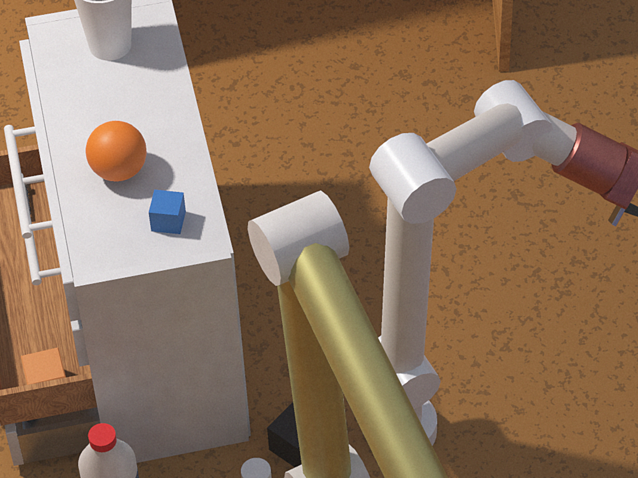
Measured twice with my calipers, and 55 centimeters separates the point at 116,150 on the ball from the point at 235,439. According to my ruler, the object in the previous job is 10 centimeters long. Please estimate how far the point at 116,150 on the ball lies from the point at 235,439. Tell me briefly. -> It comes to 55 centimeters.
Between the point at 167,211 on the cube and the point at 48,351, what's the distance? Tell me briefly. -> Straight line: 37 centimeters.
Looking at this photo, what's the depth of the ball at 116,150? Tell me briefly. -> That's 306 centimeters.
